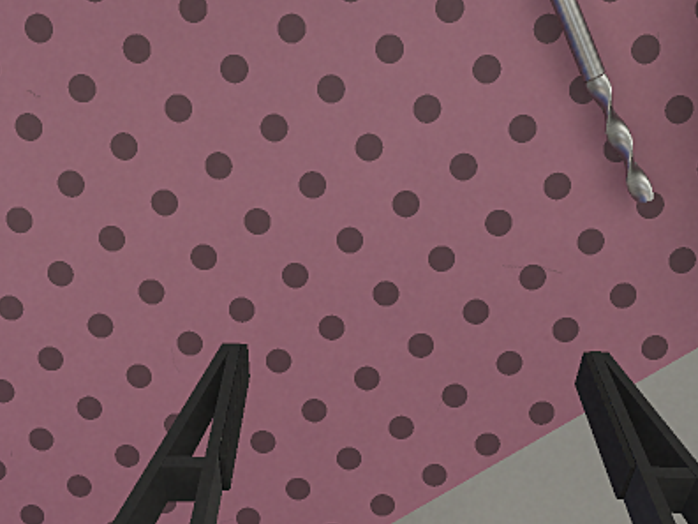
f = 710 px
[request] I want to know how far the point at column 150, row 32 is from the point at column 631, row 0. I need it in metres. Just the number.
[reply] 0.129
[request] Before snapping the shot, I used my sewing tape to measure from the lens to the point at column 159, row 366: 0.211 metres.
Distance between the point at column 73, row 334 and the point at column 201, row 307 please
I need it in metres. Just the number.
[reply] 0.039
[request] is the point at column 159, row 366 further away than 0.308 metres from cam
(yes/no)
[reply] no
